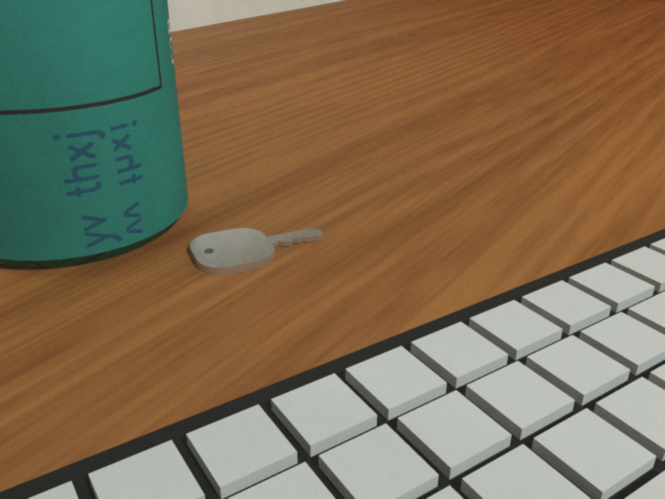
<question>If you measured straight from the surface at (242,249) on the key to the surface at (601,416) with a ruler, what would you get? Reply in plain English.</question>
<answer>0.132 m or so.</answer>
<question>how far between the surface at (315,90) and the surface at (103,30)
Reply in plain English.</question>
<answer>I'd say 0.251 m.</answer>
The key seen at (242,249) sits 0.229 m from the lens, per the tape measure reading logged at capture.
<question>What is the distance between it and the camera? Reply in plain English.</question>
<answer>It's 0.229 m away.</answer>
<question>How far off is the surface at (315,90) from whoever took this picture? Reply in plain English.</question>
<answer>0.434 m.</answer>
